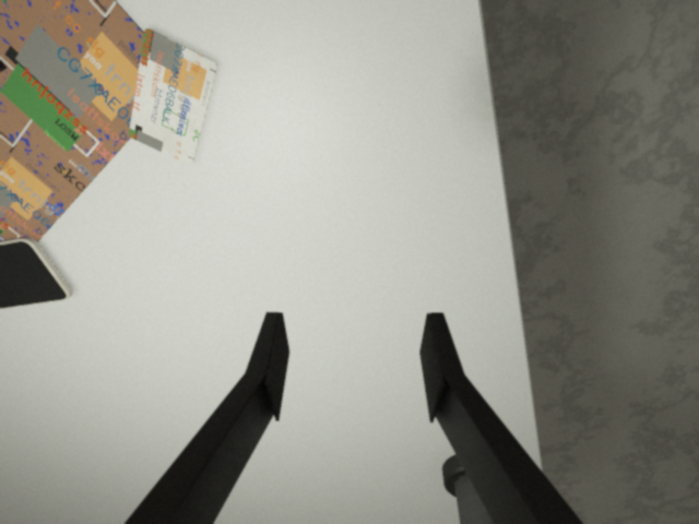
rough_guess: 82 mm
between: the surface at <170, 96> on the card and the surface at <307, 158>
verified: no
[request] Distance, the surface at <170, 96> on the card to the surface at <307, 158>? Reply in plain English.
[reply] roughly 114 mm
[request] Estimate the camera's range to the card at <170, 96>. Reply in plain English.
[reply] It's 294 mm away.
